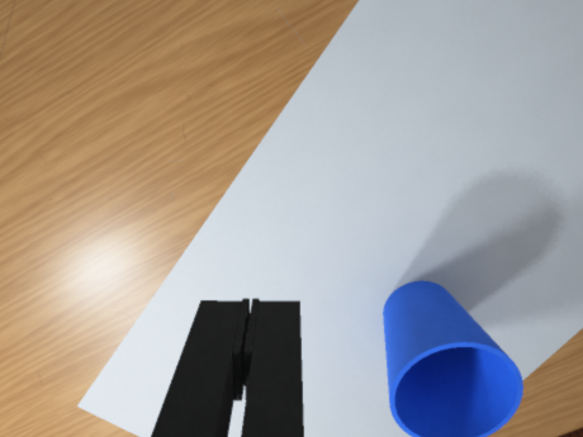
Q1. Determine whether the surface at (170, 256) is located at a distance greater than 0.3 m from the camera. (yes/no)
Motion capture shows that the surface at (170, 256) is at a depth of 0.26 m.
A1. no

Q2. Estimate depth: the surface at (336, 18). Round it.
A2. 0.21 m

